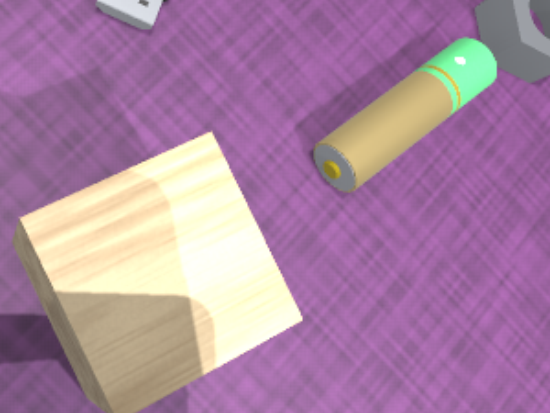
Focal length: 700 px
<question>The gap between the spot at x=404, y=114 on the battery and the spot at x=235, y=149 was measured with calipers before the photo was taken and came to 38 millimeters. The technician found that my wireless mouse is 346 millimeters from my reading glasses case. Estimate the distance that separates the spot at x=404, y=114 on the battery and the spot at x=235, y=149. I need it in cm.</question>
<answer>3.8cm.</answer>
